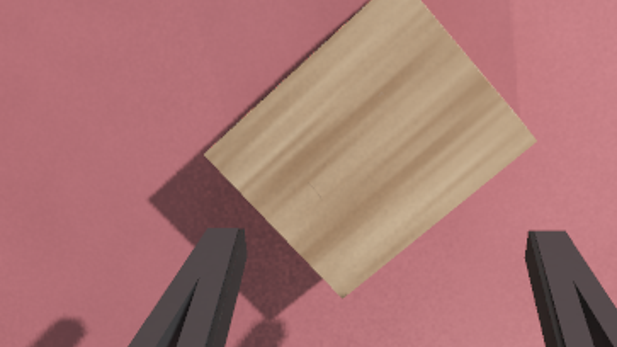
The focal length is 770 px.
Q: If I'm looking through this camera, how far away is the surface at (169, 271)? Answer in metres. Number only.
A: 0.146
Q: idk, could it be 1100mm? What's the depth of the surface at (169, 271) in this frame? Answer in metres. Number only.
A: 0.146
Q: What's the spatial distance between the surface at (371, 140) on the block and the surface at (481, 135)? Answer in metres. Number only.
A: 0.017
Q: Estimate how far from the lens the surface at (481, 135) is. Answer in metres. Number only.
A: 0.114
